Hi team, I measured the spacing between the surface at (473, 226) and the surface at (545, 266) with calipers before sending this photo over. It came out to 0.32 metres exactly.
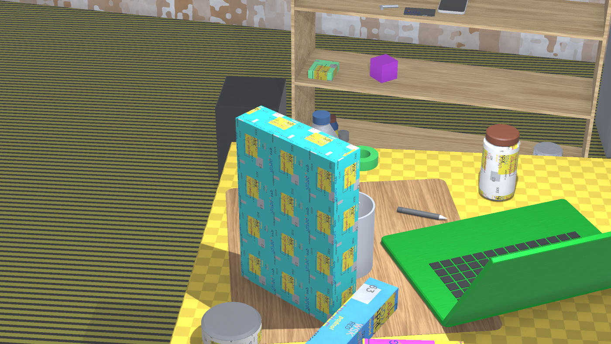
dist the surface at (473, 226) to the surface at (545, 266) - 0.32 metres
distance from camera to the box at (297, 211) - 1.47 metres
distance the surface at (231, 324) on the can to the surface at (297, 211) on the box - 0.18 metres
